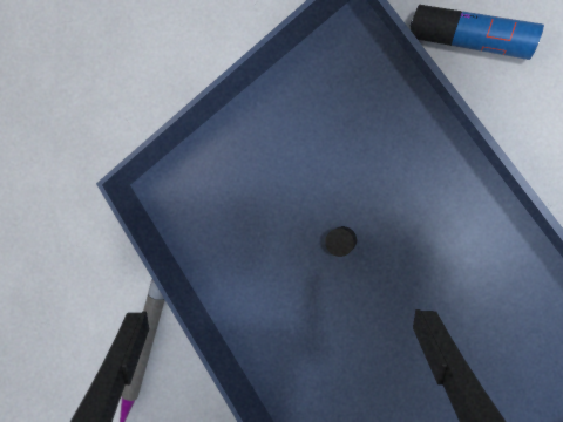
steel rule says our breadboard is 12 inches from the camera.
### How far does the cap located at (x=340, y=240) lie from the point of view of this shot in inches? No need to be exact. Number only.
11

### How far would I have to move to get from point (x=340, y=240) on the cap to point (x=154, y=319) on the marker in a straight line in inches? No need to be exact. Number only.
6

